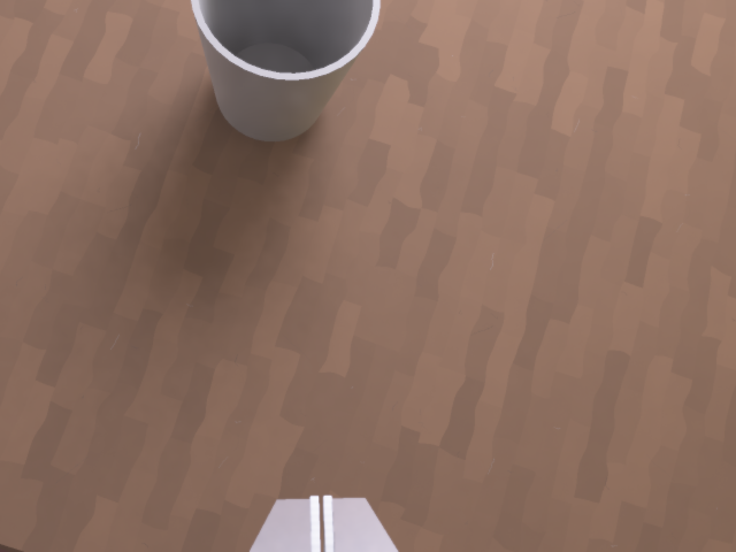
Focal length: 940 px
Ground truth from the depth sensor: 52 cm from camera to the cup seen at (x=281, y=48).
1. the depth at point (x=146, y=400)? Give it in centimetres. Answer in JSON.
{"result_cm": 46.2}
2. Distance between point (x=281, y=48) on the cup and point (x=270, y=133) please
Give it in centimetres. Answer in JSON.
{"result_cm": 5.7}
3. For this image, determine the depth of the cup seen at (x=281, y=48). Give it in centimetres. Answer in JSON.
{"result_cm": 52}
